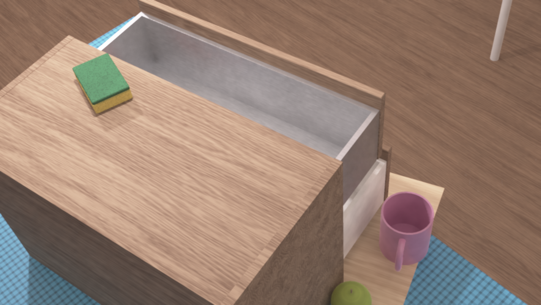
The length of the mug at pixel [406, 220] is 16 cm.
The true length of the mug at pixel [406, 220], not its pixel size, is 16 cm.
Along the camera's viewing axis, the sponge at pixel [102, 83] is 125.2 cm out.
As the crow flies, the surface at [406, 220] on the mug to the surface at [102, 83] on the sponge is 73.4 cm.
